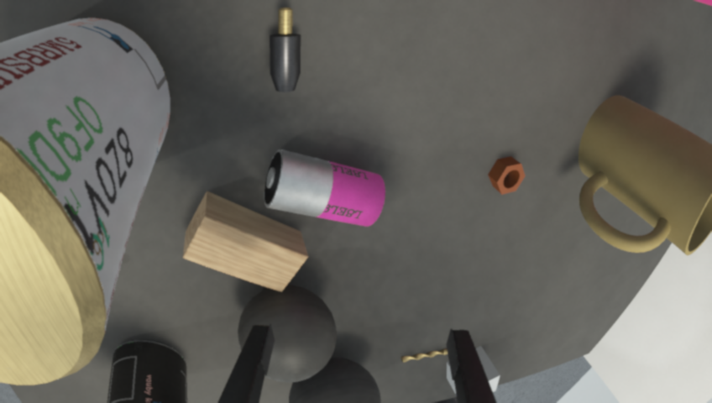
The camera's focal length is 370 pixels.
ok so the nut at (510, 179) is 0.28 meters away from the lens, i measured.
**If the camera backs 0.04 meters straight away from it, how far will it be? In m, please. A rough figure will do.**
0.32 meters

